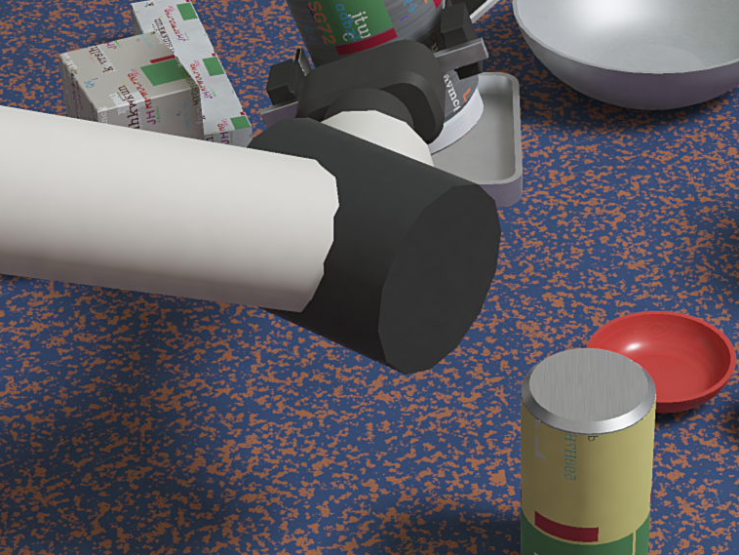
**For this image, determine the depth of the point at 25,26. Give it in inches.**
About 64.1 inches.

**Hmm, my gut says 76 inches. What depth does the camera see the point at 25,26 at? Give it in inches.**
Depth: 64.1 inches.

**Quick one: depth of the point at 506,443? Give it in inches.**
47.7 inches from the camera.

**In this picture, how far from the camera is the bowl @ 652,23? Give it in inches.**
Maybe 62 inches.

